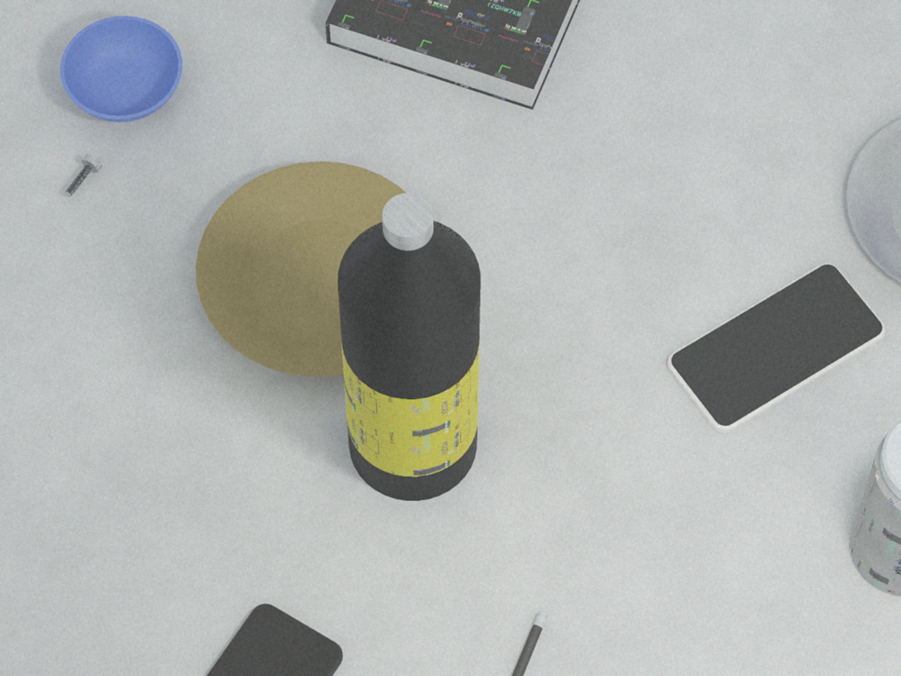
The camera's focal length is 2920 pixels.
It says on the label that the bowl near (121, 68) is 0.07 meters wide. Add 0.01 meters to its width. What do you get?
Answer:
0.08 meters
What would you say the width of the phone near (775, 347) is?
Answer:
about 0.06 meters
